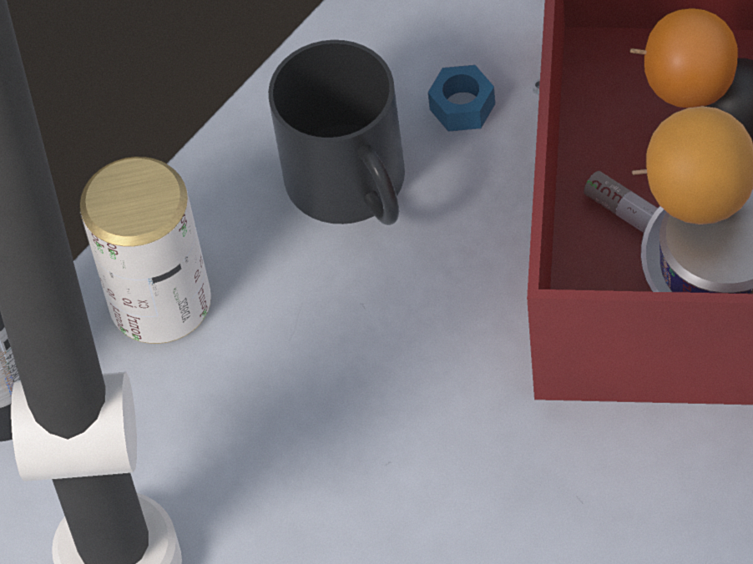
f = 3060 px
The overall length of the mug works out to 0.12 metres.
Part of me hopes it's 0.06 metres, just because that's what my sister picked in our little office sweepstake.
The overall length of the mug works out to 0.12 metres.
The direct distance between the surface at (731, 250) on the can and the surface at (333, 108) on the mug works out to 0.3 metres.
